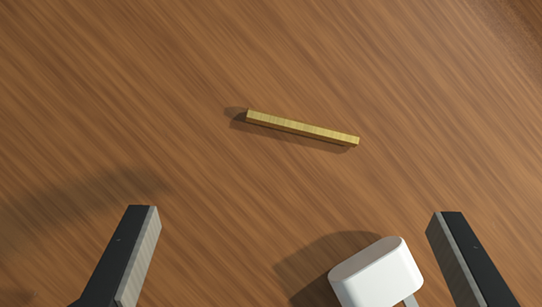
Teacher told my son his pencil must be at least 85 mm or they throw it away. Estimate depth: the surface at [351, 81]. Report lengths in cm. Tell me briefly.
The range from the camera to the surface at [351, 81] is 19.5 centimeters.

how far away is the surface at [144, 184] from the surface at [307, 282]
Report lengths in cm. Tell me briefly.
Between the surface at [307, 282] and the surface at [144, 184], the distance is 10.3 centimeters.

